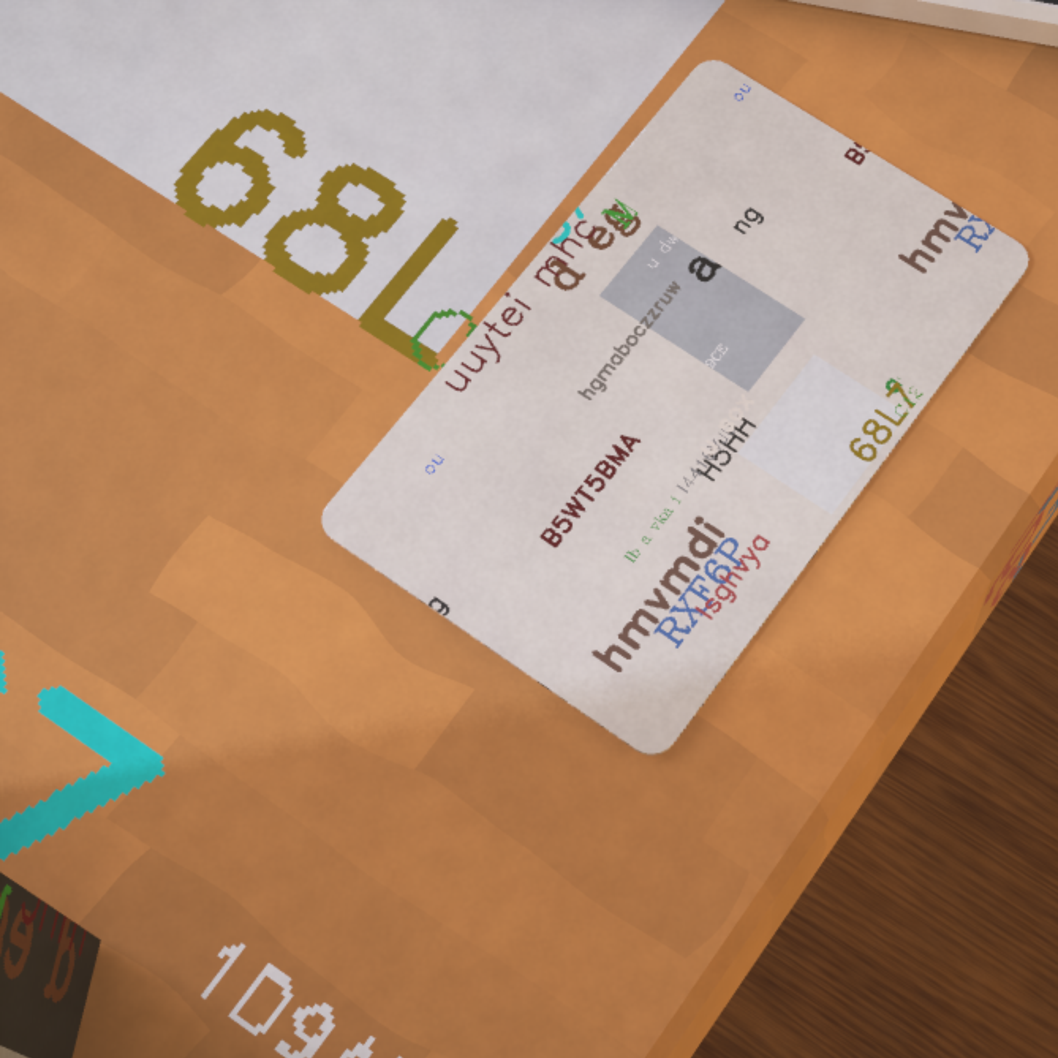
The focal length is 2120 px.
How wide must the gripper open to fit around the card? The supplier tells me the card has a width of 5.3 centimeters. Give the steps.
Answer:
True size = 5.3 cm (from the question)
No estimate is needed, so the answer is 5.3 cm.
